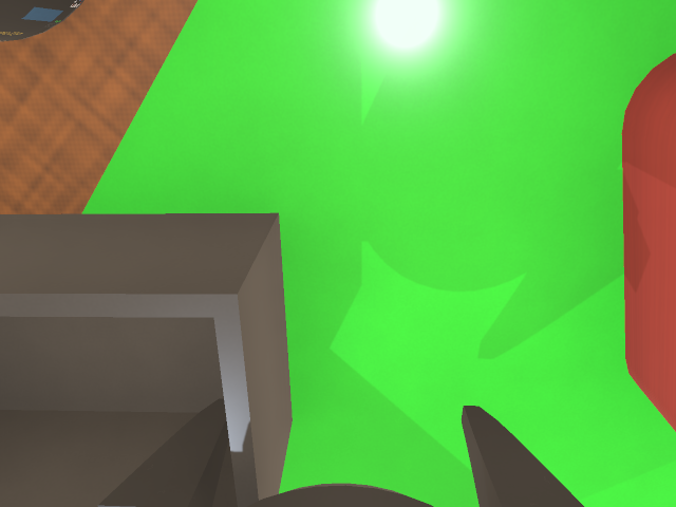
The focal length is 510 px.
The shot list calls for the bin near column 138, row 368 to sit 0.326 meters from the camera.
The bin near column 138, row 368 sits 0.172 meters from the camera.
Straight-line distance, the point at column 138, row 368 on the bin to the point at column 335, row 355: 0.067 meters.
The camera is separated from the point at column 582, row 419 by 0.175 meters.
